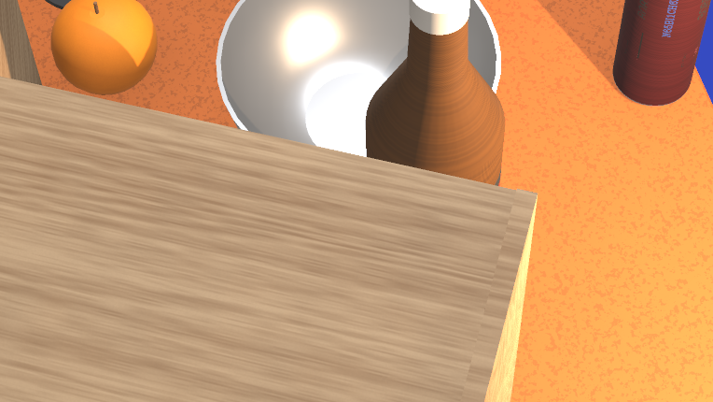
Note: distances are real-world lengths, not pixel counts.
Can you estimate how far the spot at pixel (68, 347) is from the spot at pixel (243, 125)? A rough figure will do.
17 inches
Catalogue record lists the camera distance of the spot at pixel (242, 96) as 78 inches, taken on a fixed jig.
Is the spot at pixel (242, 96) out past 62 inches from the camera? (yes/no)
yes
